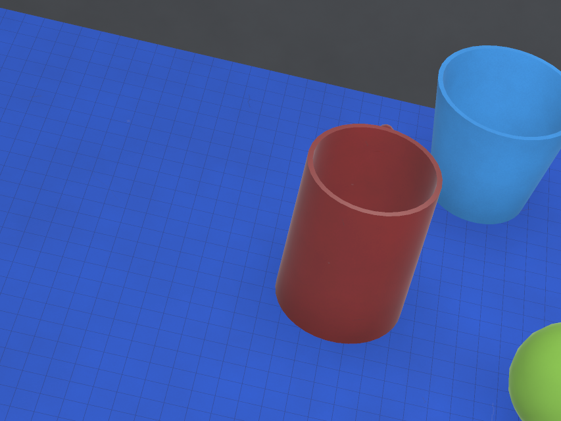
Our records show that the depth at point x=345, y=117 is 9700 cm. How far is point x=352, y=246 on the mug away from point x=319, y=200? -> 3.1 cm
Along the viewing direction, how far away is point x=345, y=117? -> That 9700 cm doesn't fit this picture. I'd estimate 110.6 cm.
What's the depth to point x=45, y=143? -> 103.5 cm
